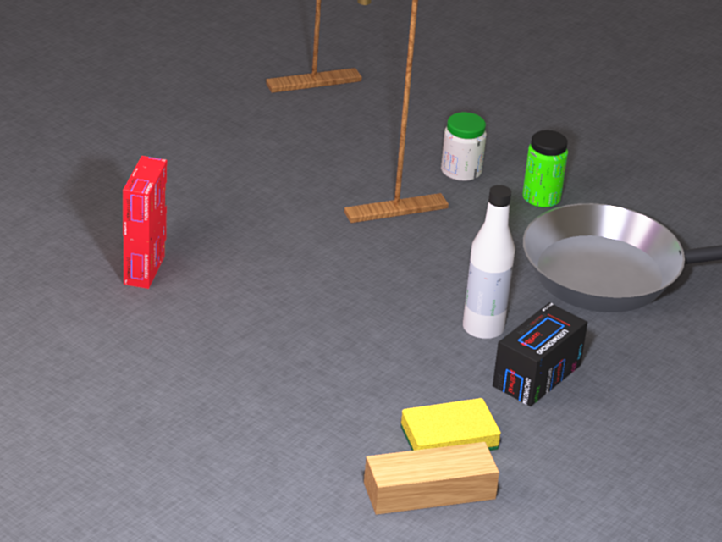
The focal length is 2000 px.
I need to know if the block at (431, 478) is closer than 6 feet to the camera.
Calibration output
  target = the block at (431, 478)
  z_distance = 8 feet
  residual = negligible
Nope.

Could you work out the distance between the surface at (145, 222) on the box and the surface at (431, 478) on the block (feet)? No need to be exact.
2

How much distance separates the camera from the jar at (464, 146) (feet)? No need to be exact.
10

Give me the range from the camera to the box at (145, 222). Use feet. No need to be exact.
9

